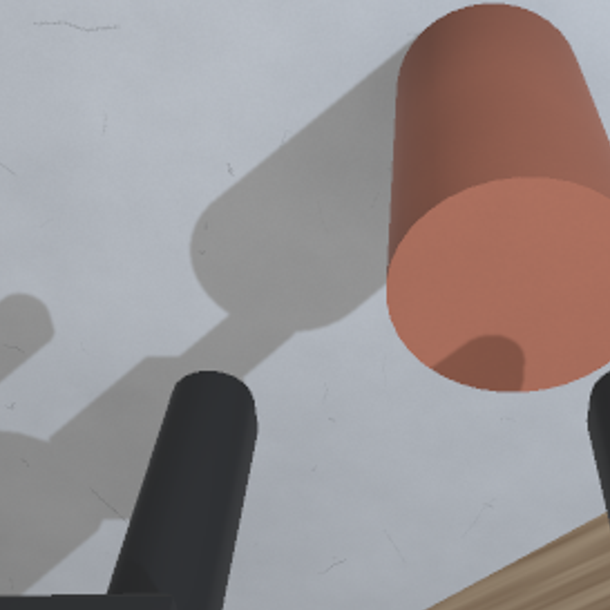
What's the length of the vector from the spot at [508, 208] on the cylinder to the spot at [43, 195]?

145 mm

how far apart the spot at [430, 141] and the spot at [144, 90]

91 mm

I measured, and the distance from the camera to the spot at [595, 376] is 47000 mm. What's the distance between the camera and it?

Roughly 256 mm. The 47000 mm figure must have the wrong number or unit.

